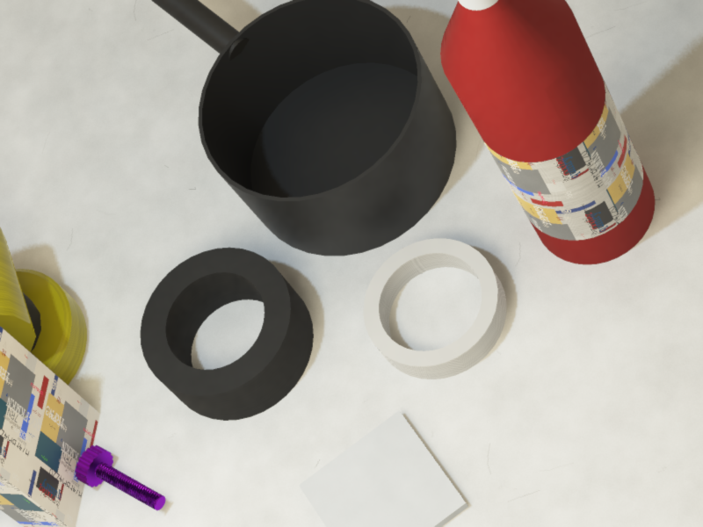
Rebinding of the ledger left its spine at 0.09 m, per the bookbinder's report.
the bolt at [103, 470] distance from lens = 1.58 m
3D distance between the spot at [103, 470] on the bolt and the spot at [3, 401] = 0.12 m
